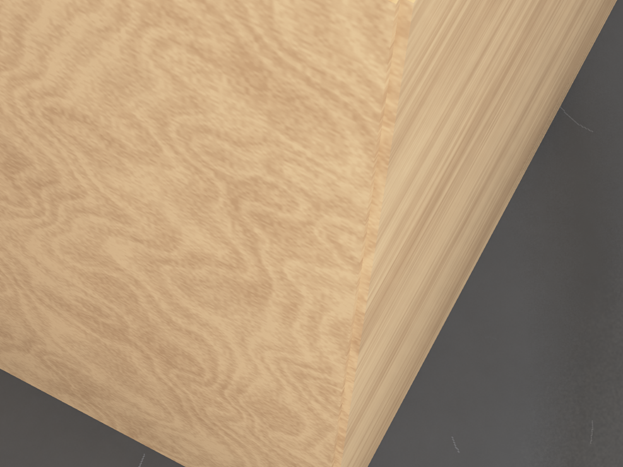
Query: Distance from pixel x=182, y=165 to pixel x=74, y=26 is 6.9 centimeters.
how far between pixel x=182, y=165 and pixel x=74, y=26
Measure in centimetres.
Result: It comes to 6.9 centimeters.
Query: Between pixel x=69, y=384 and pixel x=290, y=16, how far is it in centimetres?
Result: It comes to 46.7 centimeters.
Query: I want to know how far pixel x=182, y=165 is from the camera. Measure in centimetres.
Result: 56.7 centimeters.
